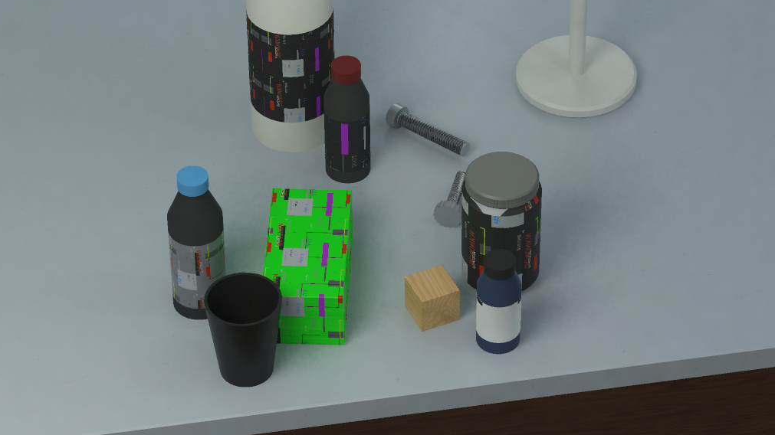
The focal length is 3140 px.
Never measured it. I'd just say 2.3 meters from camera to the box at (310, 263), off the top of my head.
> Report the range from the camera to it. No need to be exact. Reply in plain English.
Approximately 3 meters.
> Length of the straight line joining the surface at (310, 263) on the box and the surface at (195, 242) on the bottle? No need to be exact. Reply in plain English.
Roughly 0.1 meters in a straight line.
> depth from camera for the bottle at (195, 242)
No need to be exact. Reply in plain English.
About 3 meters from the camera.
